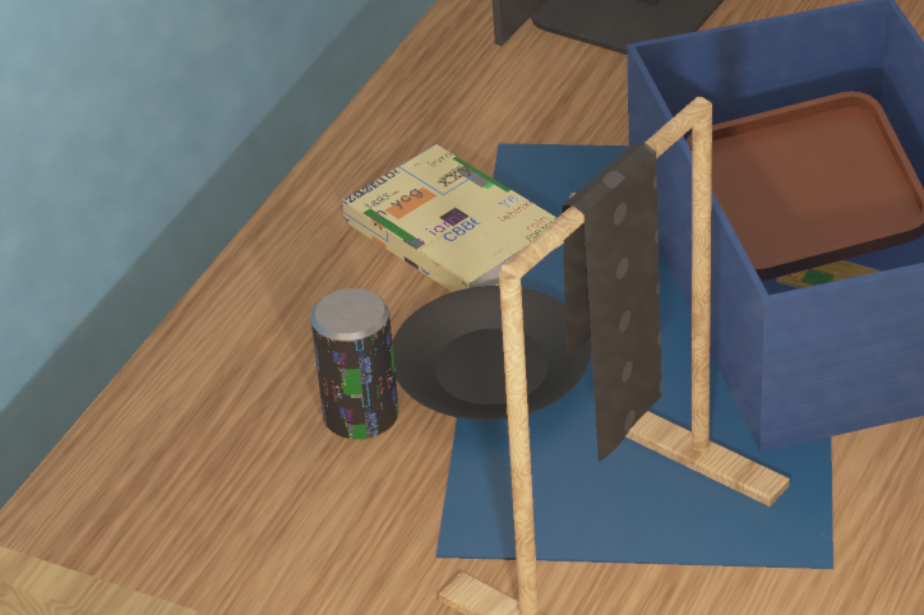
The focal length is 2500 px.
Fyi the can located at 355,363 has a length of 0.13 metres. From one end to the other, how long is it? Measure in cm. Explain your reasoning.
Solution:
True span ≈ 13.0 cm (from the question)
So the length is 13.0 cm.
